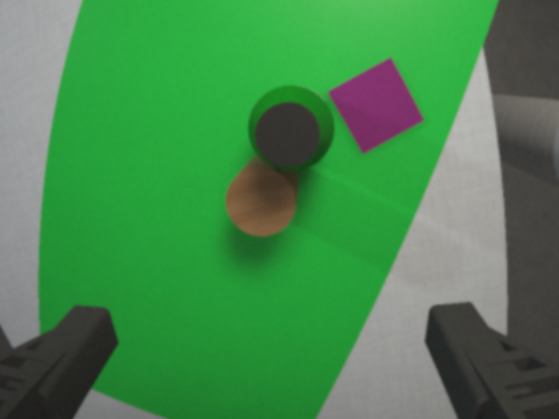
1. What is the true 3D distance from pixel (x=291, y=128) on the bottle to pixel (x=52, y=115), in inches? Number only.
8.8
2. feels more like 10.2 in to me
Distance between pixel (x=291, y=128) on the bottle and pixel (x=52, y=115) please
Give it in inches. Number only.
8.8
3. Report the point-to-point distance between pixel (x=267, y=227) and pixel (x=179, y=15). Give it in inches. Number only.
6.5
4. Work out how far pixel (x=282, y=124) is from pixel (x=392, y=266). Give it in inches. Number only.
6.7
